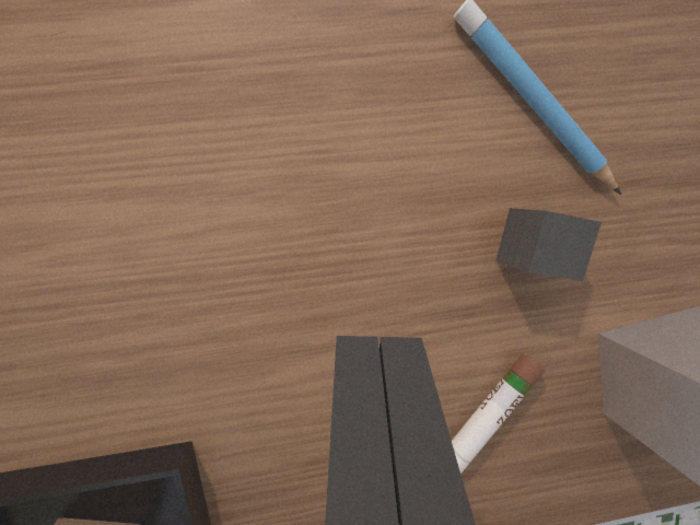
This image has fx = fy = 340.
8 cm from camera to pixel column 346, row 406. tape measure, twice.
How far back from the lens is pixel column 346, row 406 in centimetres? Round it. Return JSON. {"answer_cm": 8}
